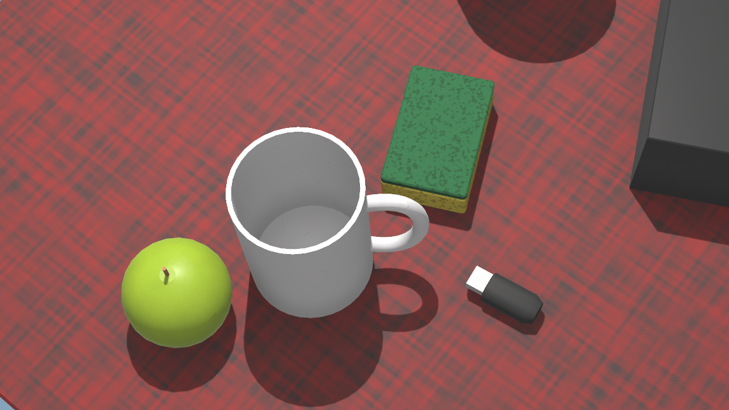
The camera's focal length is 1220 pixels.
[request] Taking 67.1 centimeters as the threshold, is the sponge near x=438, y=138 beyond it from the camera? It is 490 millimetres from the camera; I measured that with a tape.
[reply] No
